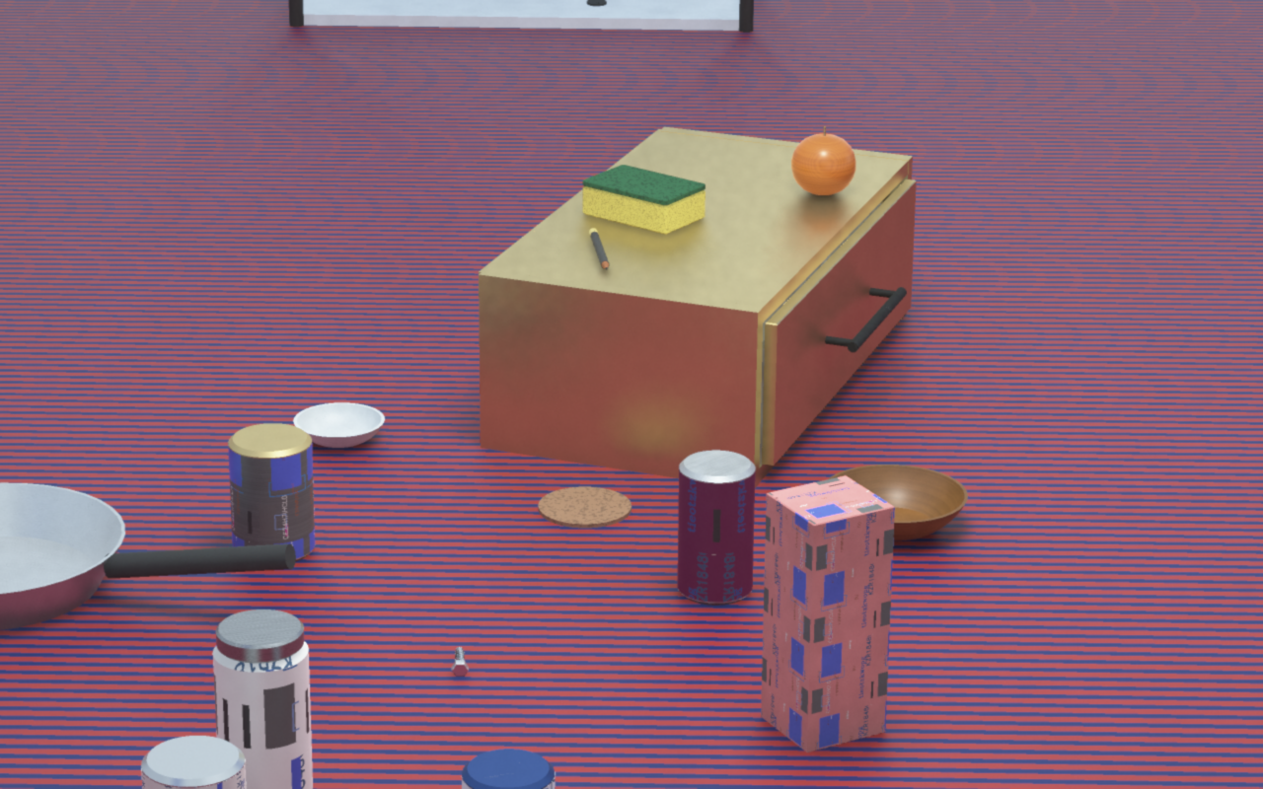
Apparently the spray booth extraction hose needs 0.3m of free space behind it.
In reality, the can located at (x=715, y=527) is 0.06m wide.
